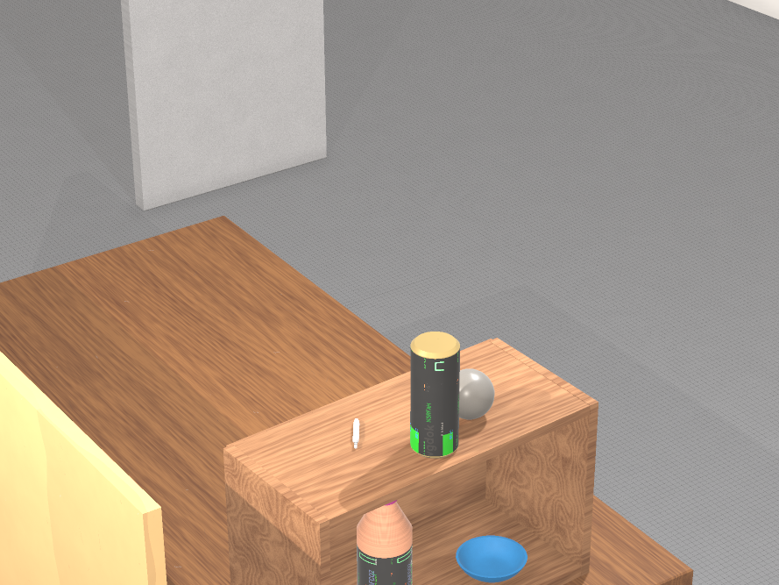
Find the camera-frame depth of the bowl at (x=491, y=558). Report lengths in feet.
8.7 feet.
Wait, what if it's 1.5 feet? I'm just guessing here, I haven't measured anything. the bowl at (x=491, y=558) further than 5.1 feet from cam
Yes.
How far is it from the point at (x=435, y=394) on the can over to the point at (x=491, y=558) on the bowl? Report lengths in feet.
1.1 feet.
